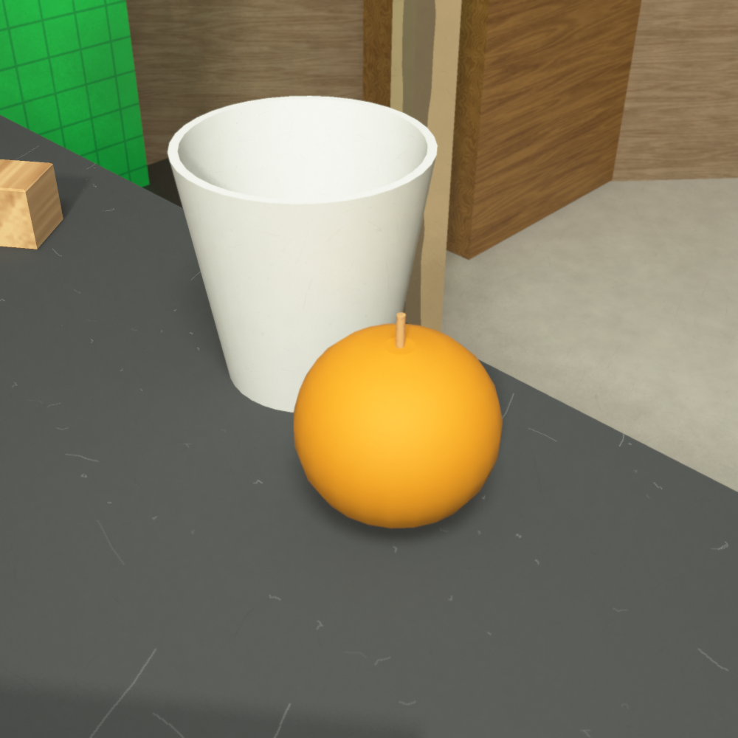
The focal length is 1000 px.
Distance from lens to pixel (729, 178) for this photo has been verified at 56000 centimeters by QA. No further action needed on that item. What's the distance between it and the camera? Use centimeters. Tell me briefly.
I think there's been a mix-up: it looks like 260.2 centimeters, not 56000 centimeters.

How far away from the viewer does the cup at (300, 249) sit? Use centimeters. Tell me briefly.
Around 29.5 centimeters.

